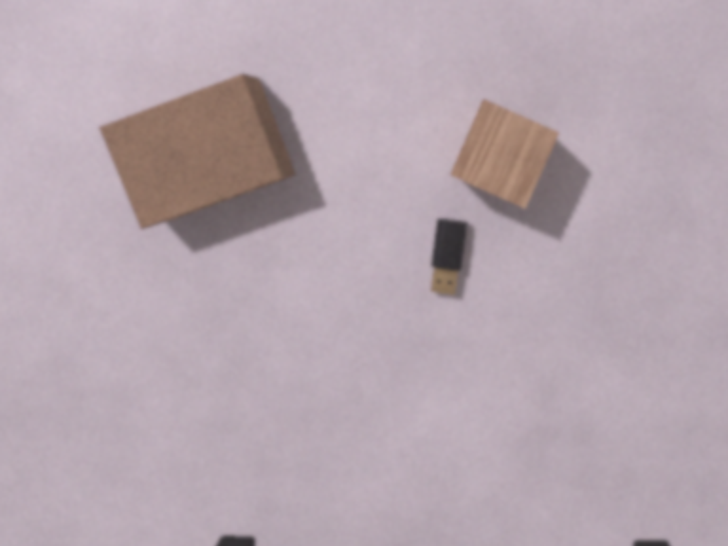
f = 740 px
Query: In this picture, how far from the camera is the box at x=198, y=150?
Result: Roughly 33.1 cm
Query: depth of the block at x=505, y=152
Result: Roughly 30.6 cm
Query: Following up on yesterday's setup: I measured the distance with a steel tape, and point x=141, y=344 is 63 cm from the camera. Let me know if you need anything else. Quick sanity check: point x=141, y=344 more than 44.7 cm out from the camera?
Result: Yes
